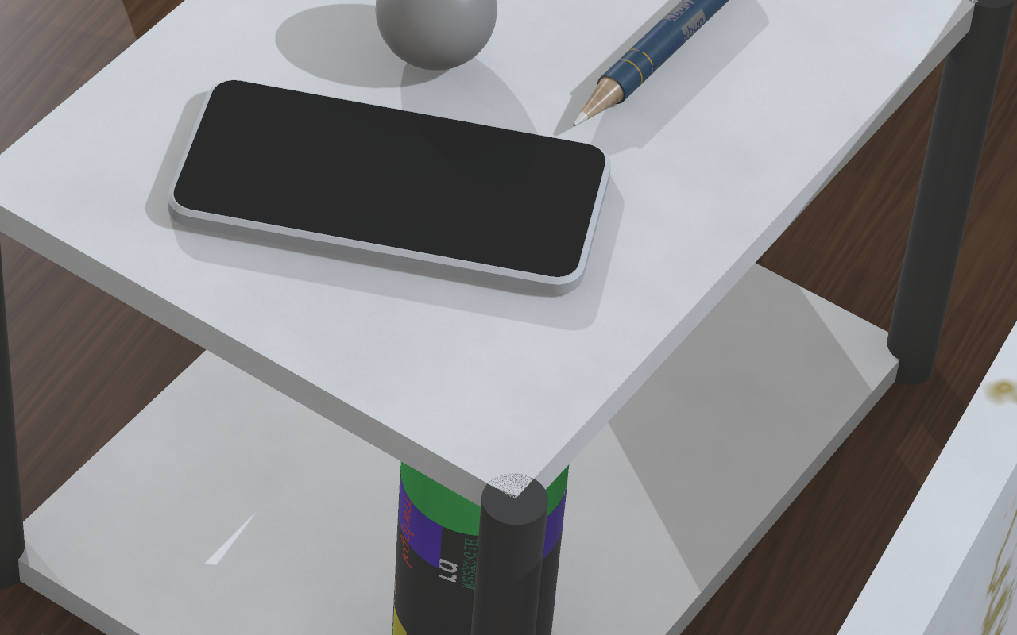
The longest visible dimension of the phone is 0.14 m.
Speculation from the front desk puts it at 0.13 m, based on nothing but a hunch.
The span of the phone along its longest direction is 0.14 m.
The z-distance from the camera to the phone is 1.12 m.
